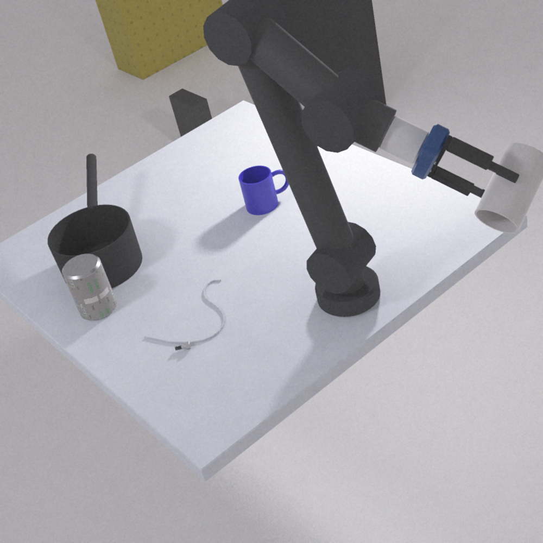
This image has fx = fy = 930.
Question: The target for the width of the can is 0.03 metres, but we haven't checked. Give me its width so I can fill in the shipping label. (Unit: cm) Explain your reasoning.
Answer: Depth: about 174.7 cm
Opposite edges: (71, 294), (108, 279)
Size in the image = sqrt((108 - 71)^2 + (294 - 279)^2) = 40 px
True size = depth * size in the image / focal length = 174.7 * 40 / 930 = 7.5 cm
